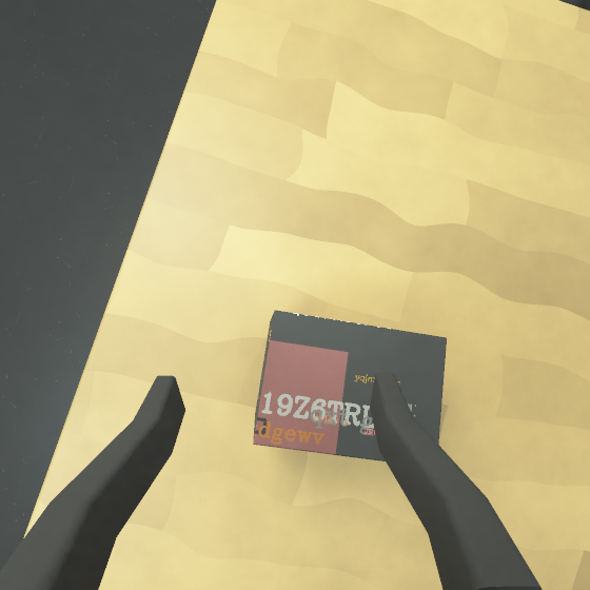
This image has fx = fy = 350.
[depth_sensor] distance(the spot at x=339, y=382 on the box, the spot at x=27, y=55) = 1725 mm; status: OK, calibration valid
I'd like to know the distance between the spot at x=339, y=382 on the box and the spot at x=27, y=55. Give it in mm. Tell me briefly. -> Straight line: 1725 mm.
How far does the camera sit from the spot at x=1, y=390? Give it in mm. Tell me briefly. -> Depth: 1099 mm.
